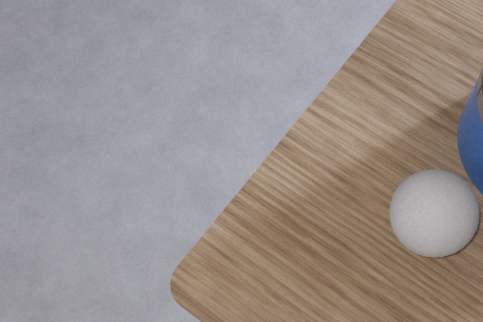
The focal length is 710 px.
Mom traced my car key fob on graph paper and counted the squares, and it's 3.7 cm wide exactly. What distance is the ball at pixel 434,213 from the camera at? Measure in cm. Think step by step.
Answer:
Physical size: about 3.8 cm
Endpoints: (389, 213), (479, 213)
Apparent size = 479 - 389 = 90 px
Distance = focal length * physical size / apparent size = 710 * 3.8 / 90 = 30.0 cm
